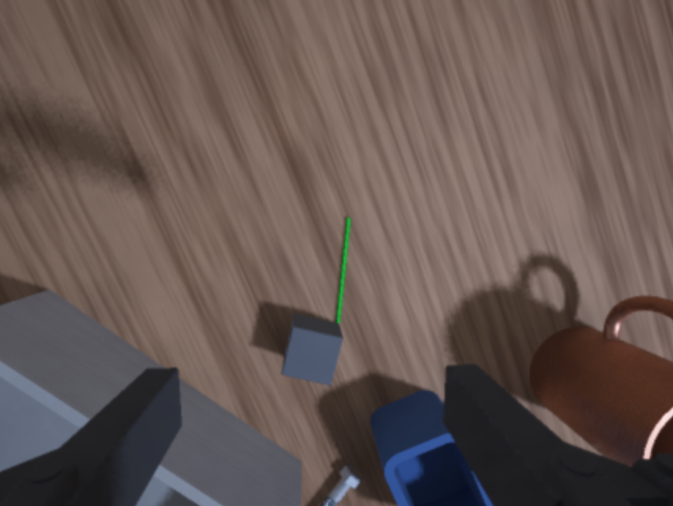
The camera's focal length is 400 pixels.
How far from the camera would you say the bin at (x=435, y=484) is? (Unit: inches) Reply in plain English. The camera is 12.7 inches from the bin at (x=435, y=484).
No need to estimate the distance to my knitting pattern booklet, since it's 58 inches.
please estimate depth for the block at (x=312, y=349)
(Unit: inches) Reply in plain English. Maybe 10.6 inches.
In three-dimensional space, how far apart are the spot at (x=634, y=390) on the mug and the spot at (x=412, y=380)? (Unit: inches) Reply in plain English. They're about 5.4 inches apart.
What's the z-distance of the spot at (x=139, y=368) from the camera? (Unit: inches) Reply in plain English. About 10.9 inches.
